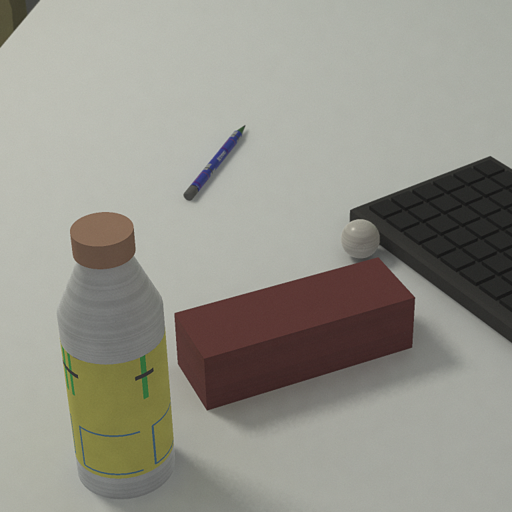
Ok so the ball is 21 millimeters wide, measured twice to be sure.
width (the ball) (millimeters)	21
